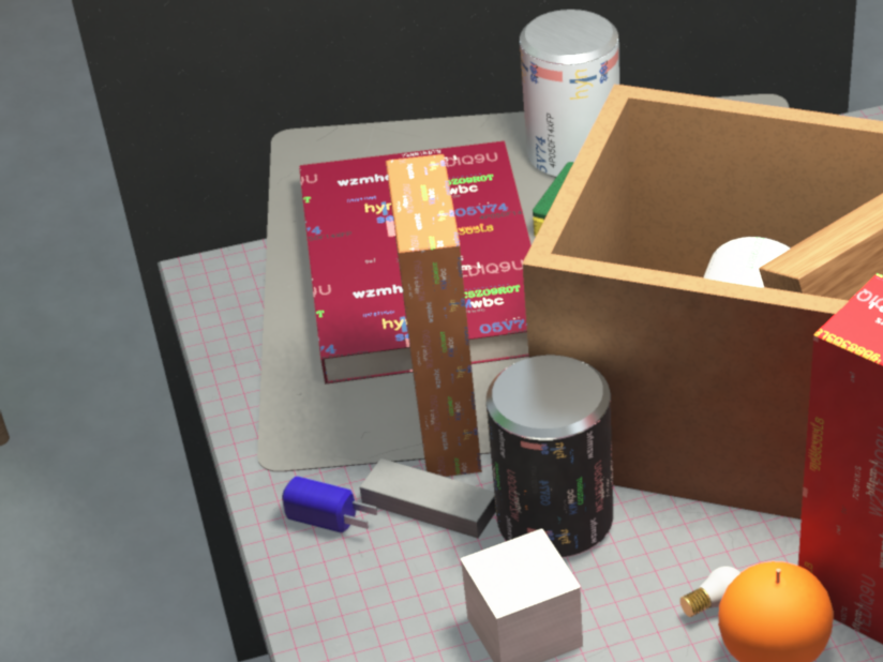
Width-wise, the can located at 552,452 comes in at 0.07 metres.
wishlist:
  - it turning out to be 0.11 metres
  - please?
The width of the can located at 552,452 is 0.07 metres.
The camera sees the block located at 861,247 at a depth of 1.14 metres.
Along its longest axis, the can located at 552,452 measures 0.11 metres.
